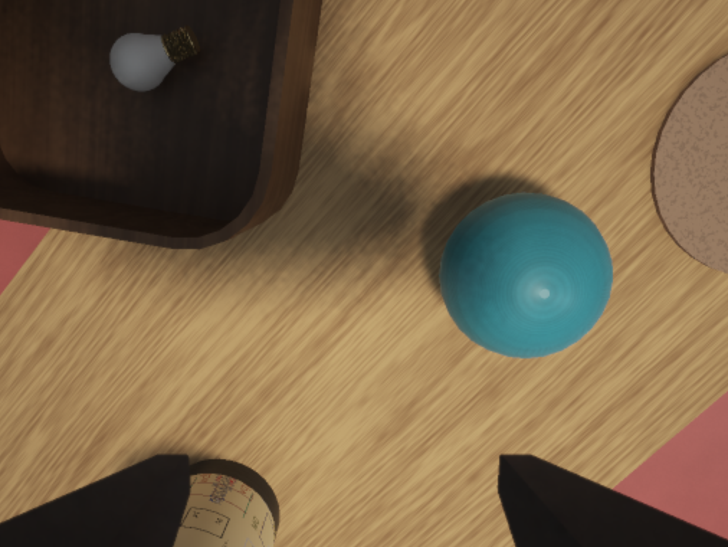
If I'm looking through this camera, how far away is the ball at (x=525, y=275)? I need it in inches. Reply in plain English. Relative to the camera, the ball at (x=525, y=275) sits at a depth of 8.2 inches.
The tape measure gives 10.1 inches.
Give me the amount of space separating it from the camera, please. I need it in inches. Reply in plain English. The camera sees the ball at (x=525, y=275) at a depth of 10.1 inches.
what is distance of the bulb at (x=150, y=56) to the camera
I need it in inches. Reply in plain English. In camera coordinates, the bulb at (x=150, y=56) has a depth of 11.6 inches.
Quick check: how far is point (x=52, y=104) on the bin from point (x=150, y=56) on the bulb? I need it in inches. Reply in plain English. As the crow flies, point (x=52, y=104) on the bin to point (x=150, y=56) on the bulb is 2.9 inches.
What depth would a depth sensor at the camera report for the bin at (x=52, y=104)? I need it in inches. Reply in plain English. The bin at (x=52, y=104) has a depth from the camera of 12.8 inches.
